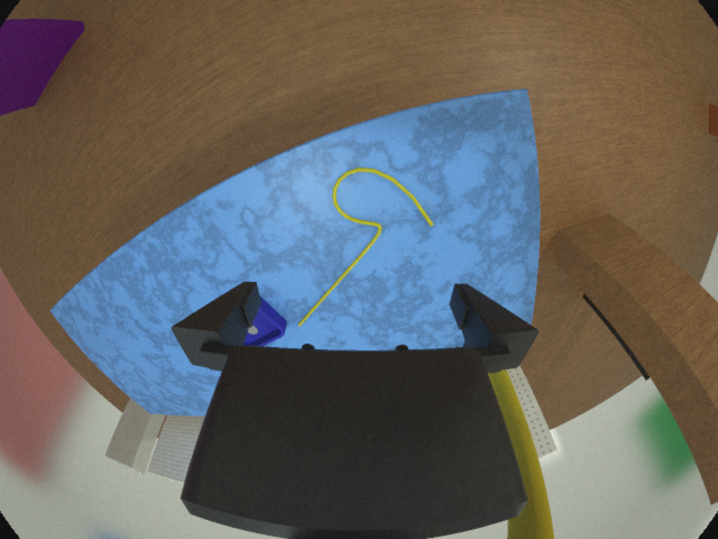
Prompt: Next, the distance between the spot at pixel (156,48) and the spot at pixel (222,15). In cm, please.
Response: 34.5 centimetres

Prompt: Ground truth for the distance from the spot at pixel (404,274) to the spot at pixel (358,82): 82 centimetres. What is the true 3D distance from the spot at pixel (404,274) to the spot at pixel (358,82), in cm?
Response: 82 centimetres

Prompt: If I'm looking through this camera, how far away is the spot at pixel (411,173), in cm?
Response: 34.4 centimetres

